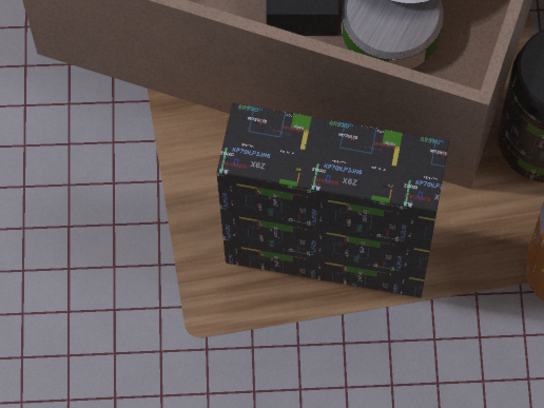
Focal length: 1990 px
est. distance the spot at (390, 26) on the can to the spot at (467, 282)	0.22 meters
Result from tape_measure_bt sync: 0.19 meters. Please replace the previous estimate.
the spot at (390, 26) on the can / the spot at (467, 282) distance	0.19 meters
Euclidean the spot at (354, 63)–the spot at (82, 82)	0.25 meters
